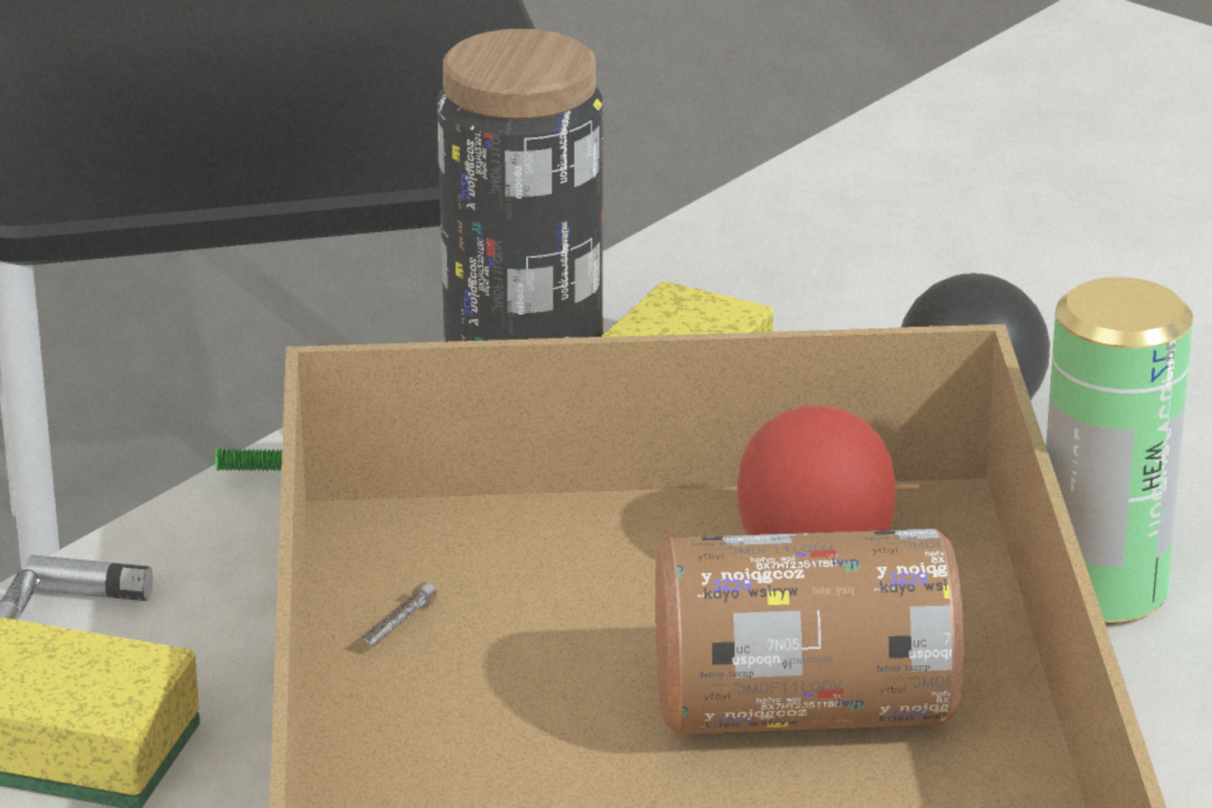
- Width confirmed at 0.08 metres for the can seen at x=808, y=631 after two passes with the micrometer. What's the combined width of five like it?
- 0.4 metres.
